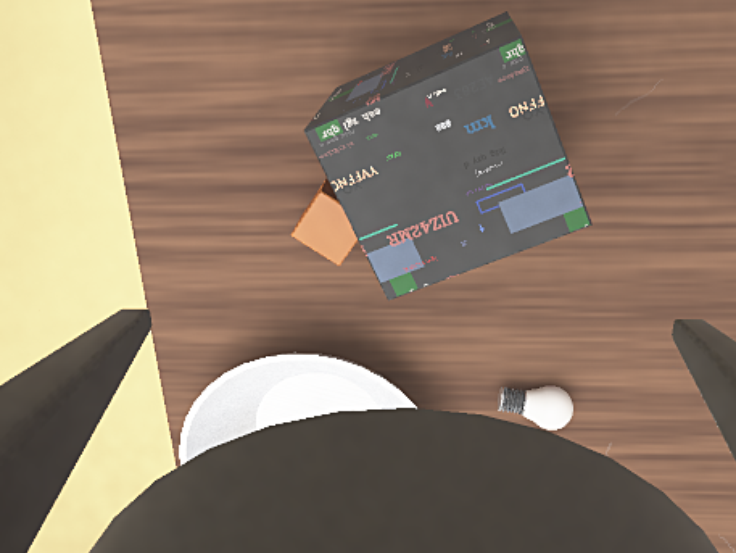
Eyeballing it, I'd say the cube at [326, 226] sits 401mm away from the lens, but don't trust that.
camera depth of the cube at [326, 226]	321mm
